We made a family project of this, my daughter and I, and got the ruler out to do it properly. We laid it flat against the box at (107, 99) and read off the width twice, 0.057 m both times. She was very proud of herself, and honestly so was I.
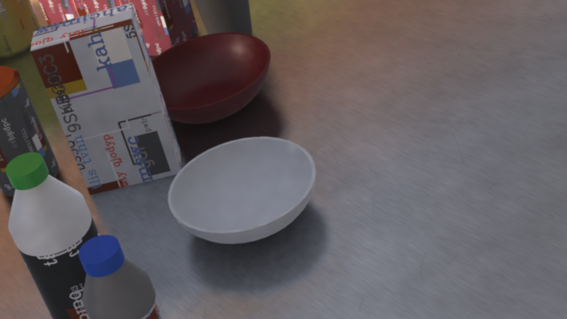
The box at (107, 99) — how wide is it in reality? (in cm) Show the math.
Actual size: about 5.7 cm (given)
There's nothing to calculate: the width is 5.7 cm.
